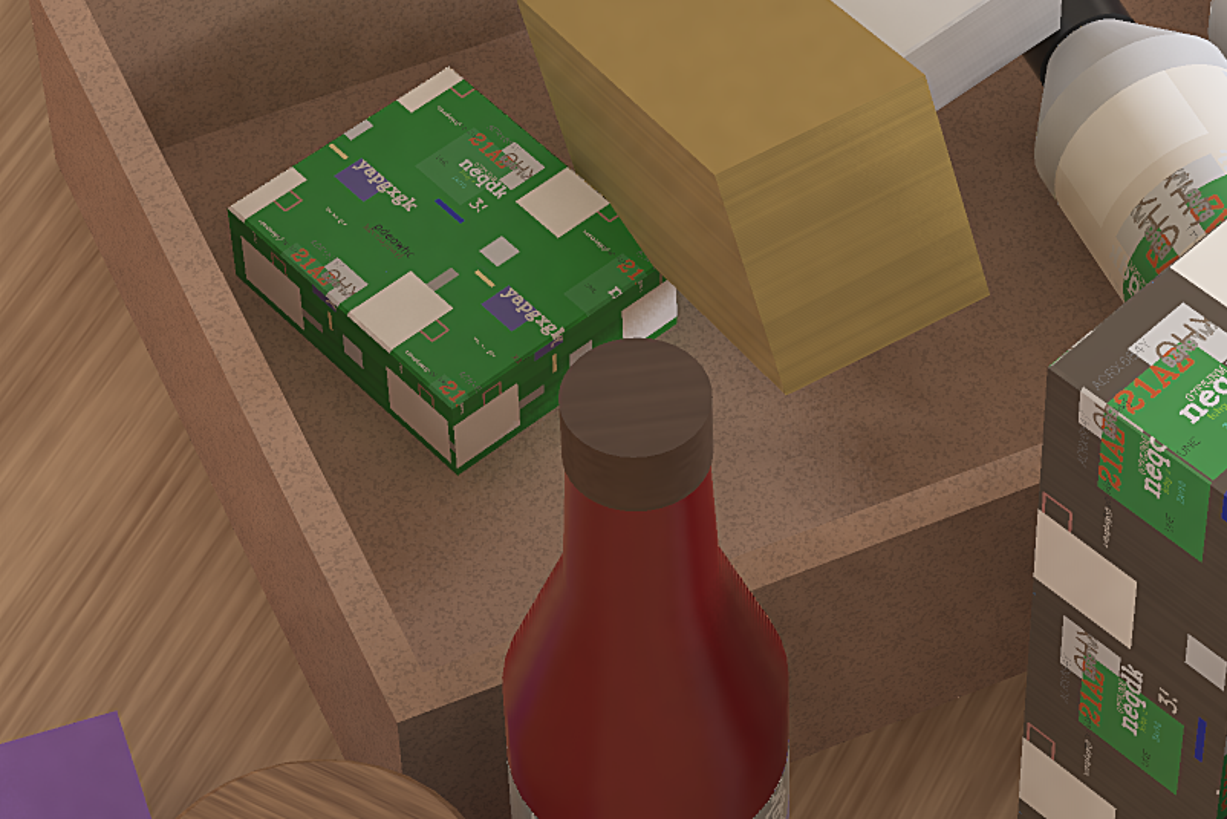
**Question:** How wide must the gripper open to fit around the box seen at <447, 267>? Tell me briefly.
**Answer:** Probably around 8 cm.

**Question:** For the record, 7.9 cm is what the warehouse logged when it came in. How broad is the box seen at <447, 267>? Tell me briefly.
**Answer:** 7.9 cm wide.

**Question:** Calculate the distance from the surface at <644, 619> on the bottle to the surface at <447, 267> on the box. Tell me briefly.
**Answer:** I get 27 cm.

